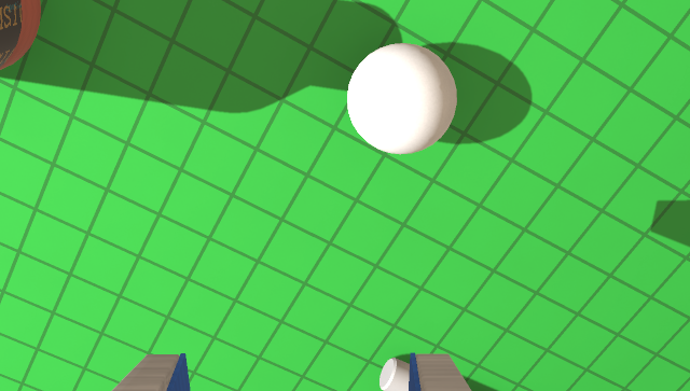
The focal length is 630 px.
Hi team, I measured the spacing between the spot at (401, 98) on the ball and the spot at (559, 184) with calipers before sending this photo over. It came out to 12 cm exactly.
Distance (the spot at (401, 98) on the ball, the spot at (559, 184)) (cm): 12
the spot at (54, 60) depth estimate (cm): 31.1
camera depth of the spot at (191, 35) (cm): 30.6
